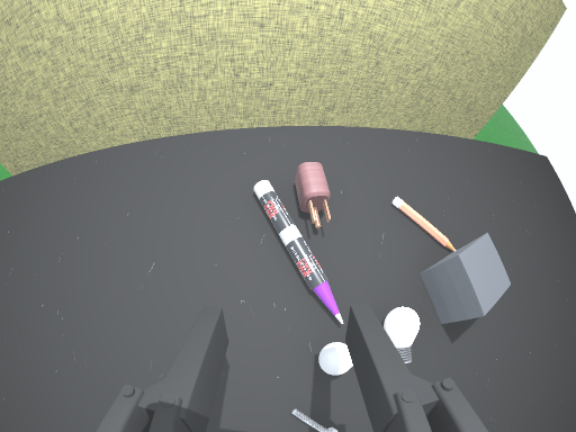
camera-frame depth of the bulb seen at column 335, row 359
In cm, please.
I'd estimate 14 cm.
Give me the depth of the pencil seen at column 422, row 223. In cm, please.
Roughly 22.1 cm.
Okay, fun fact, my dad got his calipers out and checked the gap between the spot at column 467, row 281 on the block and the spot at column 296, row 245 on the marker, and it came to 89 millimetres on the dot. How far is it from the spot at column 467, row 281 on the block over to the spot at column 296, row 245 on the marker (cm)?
The answer is 8.9 cm.
